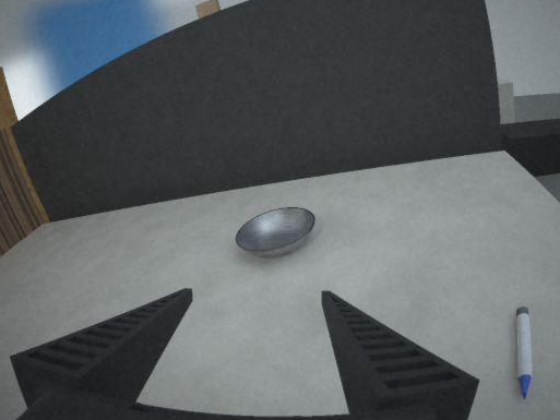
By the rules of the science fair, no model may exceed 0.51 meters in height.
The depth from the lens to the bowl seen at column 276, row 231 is 0.492 meters.
